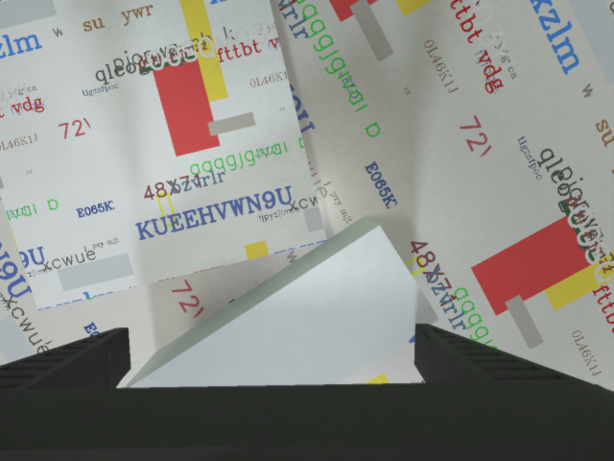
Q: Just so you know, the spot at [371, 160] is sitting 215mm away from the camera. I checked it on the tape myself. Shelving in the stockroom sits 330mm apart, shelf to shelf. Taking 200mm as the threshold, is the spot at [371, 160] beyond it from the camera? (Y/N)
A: Y.
